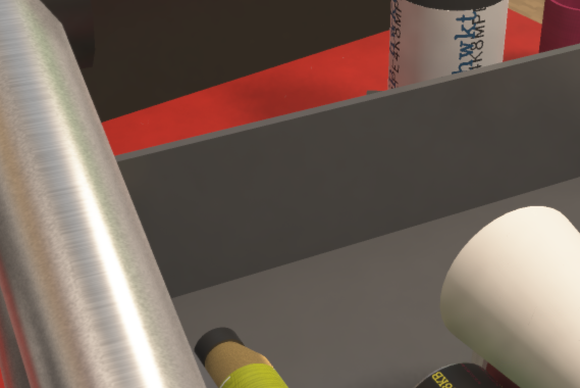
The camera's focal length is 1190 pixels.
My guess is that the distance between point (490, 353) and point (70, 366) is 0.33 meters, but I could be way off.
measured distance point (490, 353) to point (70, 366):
0.284 meters
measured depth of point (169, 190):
0.78 meters
